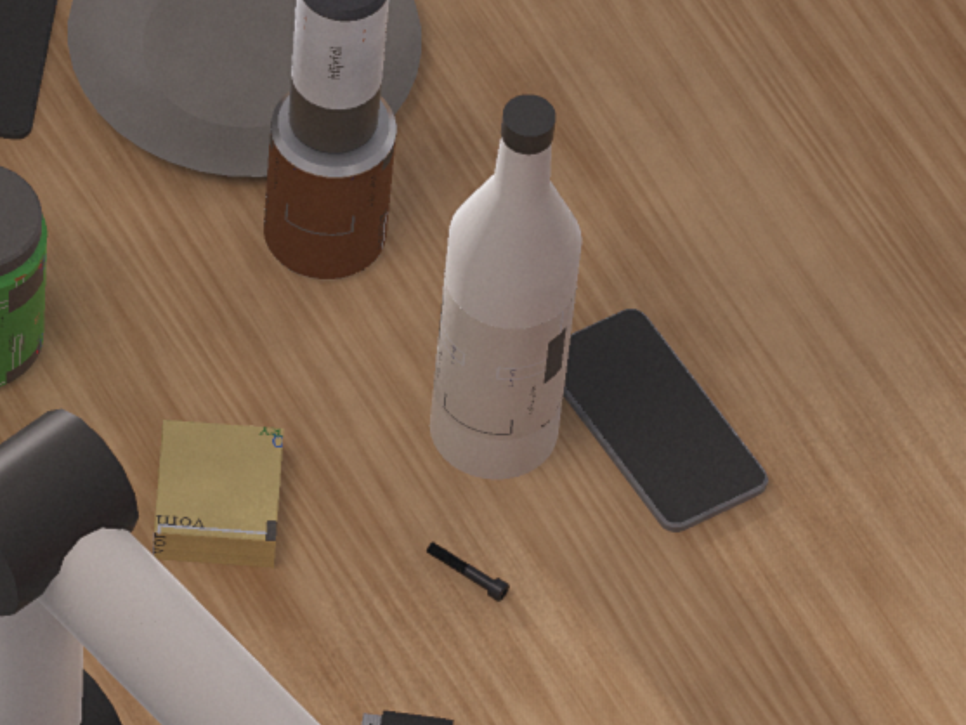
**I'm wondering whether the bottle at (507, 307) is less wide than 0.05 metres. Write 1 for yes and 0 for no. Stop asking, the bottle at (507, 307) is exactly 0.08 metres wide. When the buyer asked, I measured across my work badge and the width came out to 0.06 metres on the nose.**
0

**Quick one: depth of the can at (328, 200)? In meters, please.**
5.14 metres

